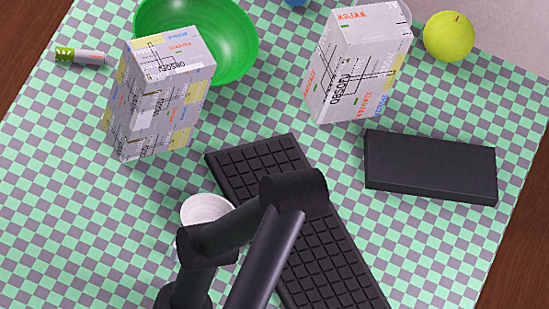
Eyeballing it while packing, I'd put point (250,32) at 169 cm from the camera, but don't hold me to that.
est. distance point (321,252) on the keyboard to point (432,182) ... 21 cm
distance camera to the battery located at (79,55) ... 318 cm
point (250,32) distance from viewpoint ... 324 cm
